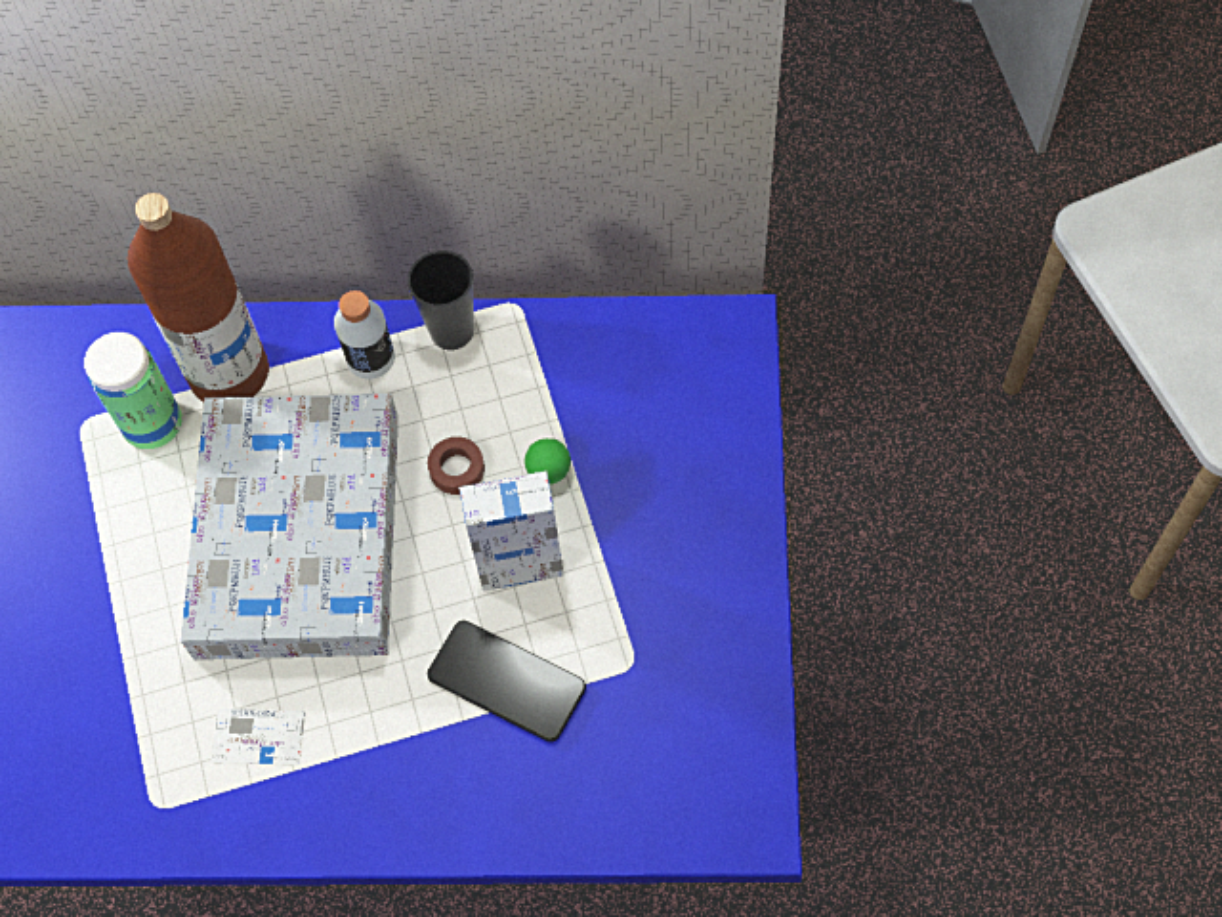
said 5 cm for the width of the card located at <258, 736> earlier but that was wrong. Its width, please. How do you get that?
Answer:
Distance ~ 174.1 cm
Edge pixels: (258, 709), (258, 763)
Apparent size = 763 - 709 = 54 px
Focal length ~ 1800 px
True size = distance * apparent size / focal length = 174.1 * 54 / 1800 = 5.2 cm
